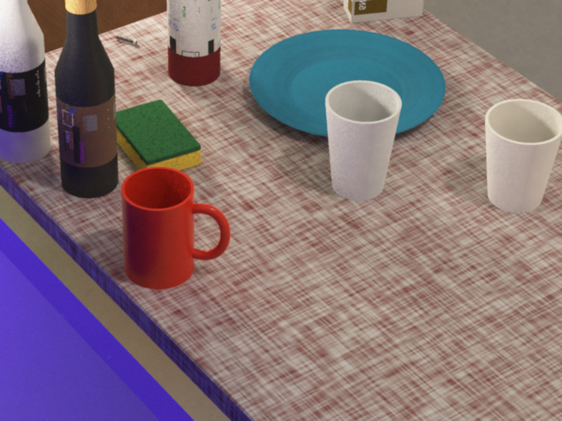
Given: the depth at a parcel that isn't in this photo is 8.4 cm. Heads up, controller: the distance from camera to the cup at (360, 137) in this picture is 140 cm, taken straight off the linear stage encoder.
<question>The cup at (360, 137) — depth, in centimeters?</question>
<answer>140</answer>
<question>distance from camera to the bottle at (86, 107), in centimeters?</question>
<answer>139</answer>
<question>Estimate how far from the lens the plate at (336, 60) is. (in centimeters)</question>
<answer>161</answer>
